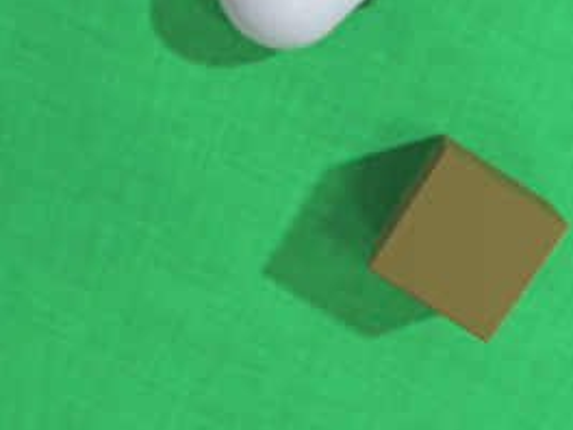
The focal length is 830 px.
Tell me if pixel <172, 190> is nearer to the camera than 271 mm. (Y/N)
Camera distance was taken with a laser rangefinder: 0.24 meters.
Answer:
Y
